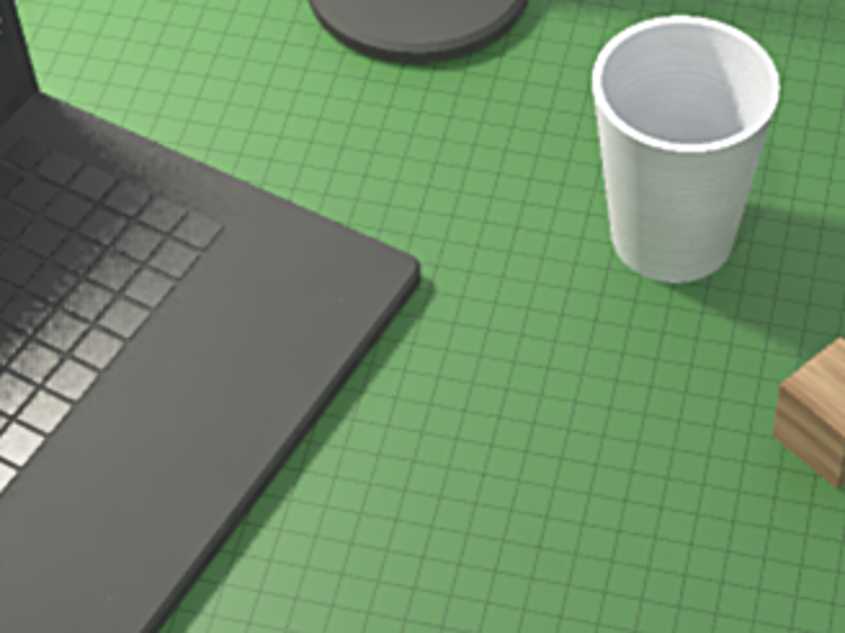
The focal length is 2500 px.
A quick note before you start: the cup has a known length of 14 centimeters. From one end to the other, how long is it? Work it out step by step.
Physical size ≈ 14.0 cm (from the question)
So the length is 14.0 cm.
